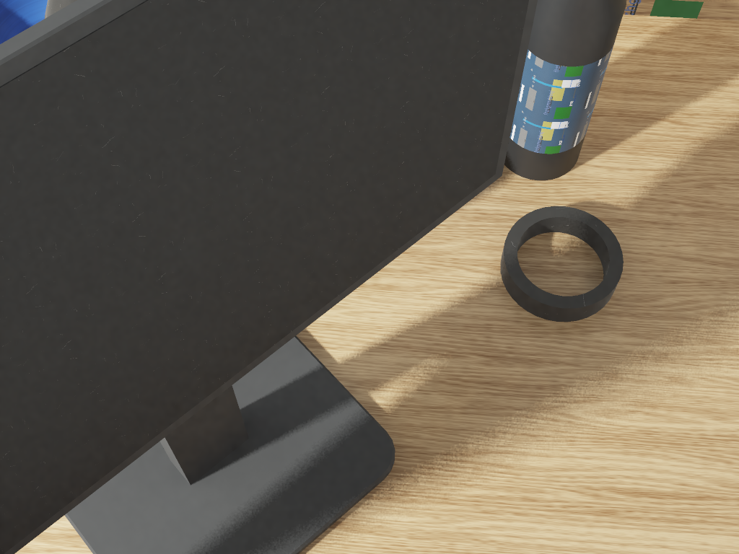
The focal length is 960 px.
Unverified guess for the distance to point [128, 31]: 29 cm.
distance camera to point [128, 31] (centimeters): 34.4
